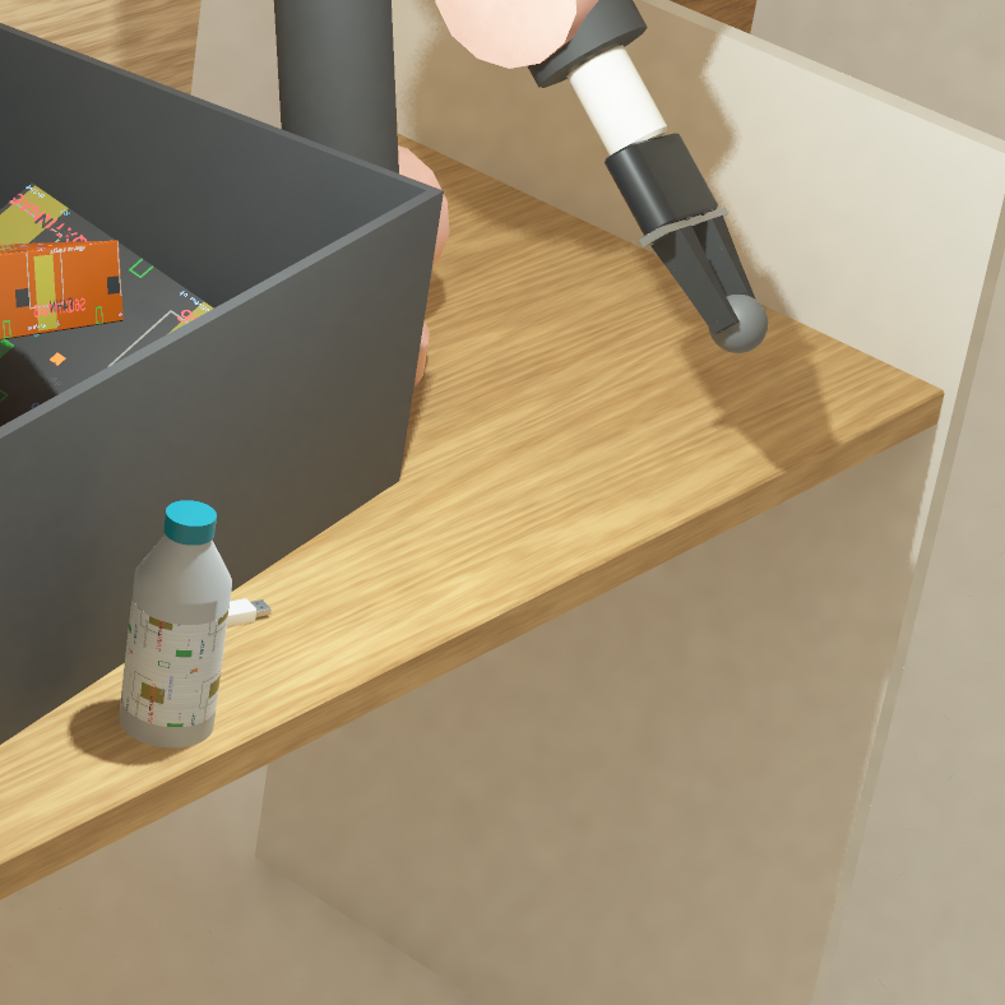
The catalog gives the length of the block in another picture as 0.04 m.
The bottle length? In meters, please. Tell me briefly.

close to 0.15 m

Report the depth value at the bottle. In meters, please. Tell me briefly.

Around 2.1 m.

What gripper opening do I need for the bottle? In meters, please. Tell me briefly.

Looks like 0.06 m.

